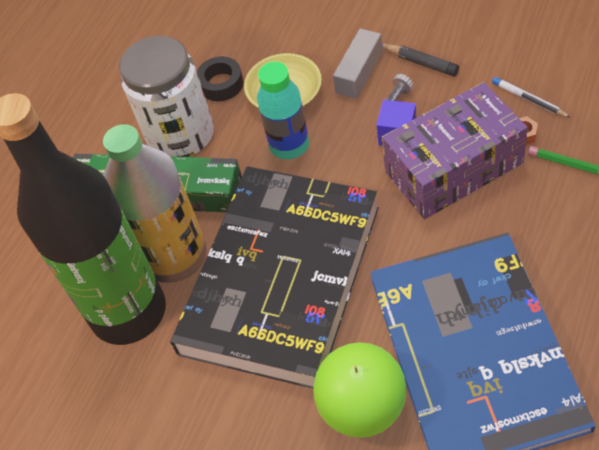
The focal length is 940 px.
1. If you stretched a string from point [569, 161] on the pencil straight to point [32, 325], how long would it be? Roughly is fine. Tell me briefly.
Close to 56 cm.
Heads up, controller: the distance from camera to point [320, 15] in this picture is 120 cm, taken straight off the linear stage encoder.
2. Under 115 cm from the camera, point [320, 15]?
no
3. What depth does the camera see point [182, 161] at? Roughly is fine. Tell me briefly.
105 cm.
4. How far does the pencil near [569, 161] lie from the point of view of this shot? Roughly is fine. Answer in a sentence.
The camera is 101 cm from the pencil near [569, 161].
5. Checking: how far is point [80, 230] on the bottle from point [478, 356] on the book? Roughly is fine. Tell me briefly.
39 cm
